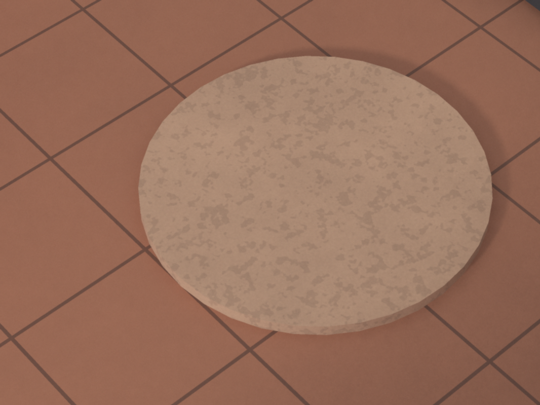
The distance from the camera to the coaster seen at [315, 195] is 44 centimeters.
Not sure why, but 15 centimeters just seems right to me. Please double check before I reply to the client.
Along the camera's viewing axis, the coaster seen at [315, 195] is 44 centimeters out.
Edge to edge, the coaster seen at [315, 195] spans 10 centimeters.
